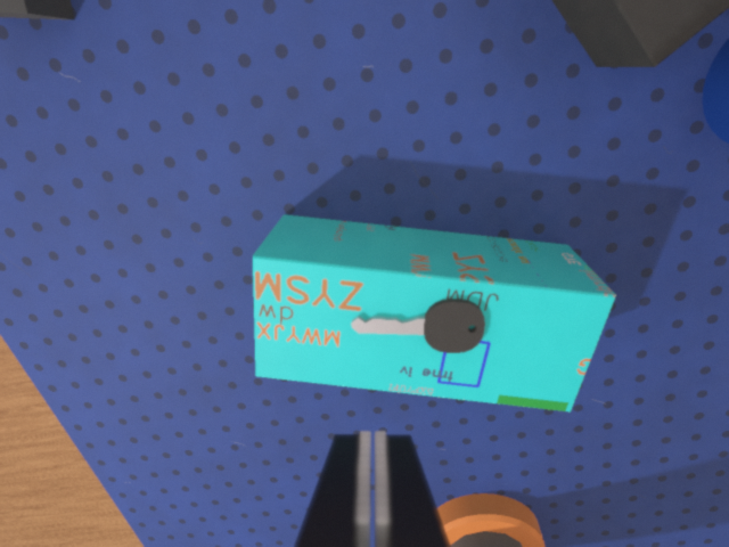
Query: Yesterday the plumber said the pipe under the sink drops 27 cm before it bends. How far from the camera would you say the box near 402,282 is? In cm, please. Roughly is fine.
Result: 19 cm
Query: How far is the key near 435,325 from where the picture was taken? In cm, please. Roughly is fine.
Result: 20 cm
